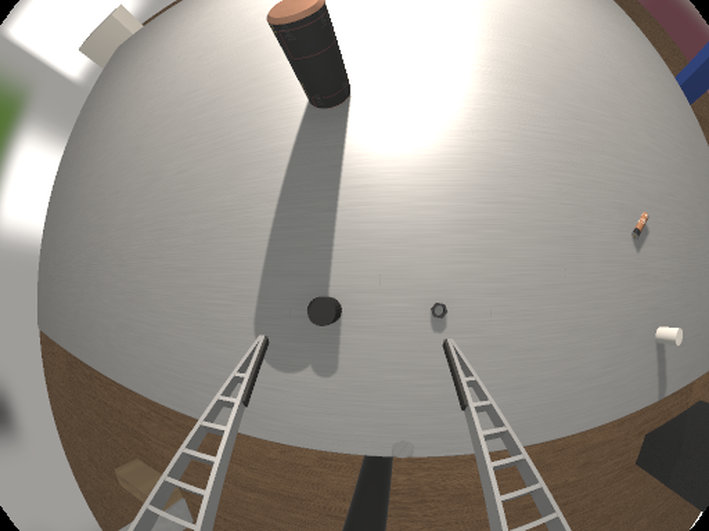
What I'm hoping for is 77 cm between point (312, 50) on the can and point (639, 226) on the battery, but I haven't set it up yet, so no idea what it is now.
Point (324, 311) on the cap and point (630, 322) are 34.8 cm apart.
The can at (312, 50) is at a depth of 18 cm.
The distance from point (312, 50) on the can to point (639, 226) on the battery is 40.3 cm.
